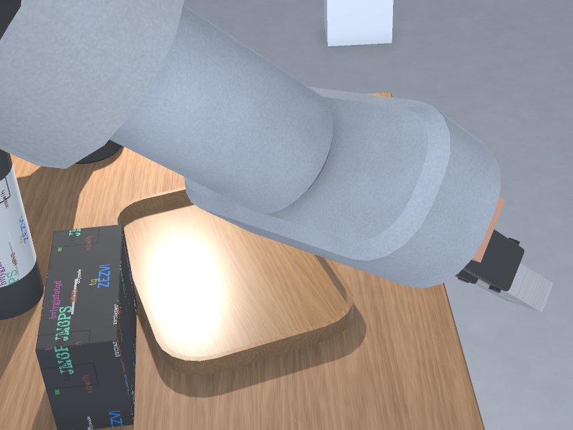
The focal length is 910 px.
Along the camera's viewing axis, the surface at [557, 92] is 249.5 centimeters out.
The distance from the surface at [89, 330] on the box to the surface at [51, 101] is 54.7 centimeters.
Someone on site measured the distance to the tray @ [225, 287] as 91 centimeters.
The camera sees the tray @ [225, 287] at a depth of 91 centimeters.
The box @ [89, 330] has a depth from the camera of 72.6 centimeters.
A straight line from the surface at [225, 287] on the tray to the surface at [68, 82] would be 71.4 centimeters long.
